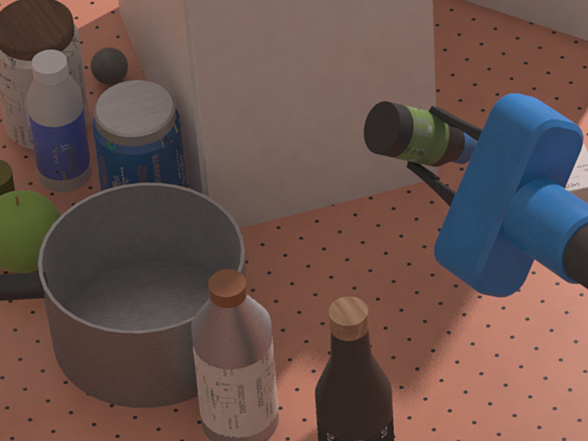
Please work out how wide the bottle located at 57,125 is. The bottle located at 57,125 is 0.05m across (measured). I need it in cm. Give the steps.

True size = 5.0 cm, as given
Answer: 5.0 cm
